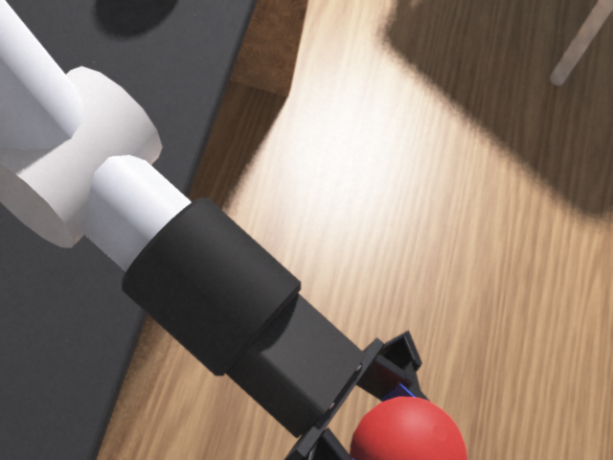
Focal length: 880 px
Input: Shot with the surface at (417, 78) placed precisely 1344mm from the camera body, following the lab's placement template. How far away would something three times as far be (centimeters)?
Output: 403.2 centimetres
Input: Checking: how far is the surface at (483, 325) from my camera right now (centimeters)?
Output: ~118 centimetres
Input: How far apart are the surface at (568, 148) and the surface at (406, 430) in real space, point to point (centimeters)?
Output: ~103.4 centimetres
